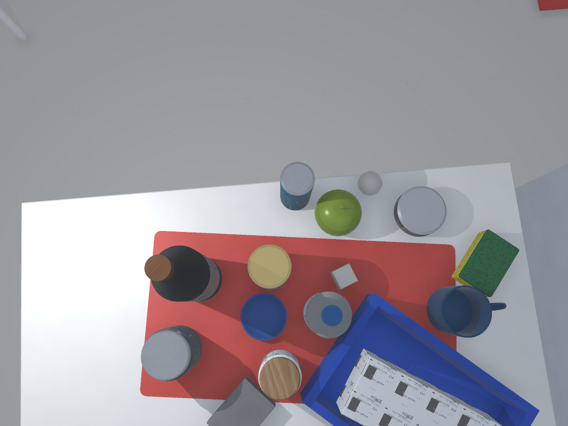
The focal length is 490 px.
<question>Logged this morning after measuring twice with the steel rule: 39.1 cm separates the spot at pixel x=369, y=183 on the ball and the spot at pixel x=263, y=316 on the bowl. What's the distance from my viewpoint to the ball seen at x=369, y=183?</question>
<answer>112.8 cm.</answer>
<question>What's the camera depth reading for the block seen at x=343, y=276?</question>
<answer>110.1 cm.</answer>
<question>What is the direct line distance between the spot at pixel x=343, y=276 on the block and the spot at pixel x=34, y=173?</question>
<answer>197.7 cm.</answer>
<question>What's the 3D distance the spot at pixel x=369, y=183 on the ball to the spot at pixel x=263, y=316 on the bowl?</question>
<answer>39.1 cm.</answer>
